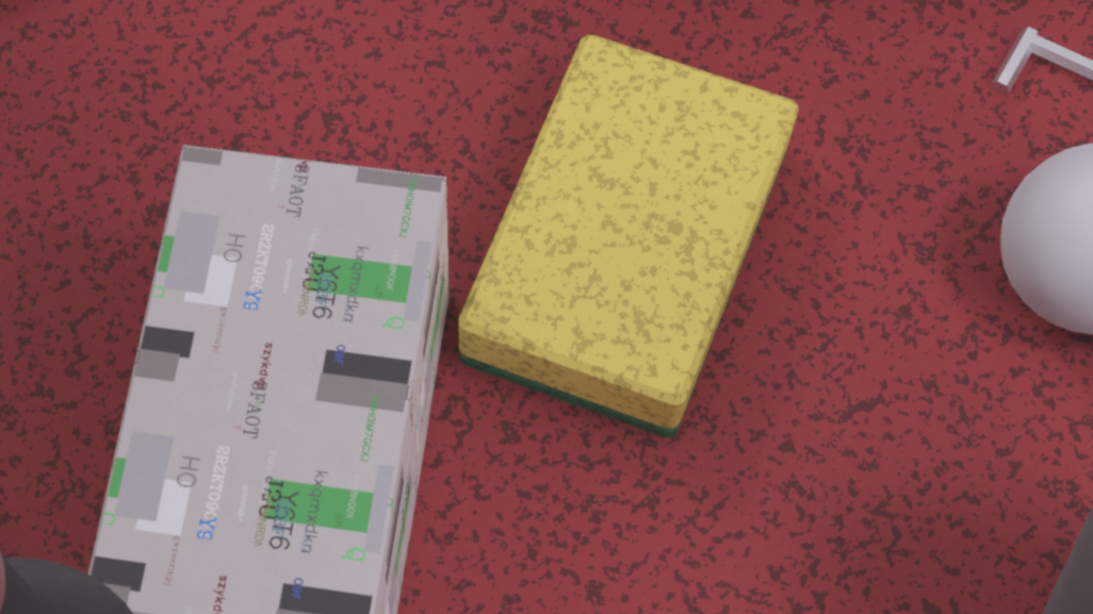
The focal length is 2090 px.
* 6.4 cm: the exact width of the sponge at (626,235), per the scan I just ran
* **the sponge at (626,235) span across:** 6.4 cm
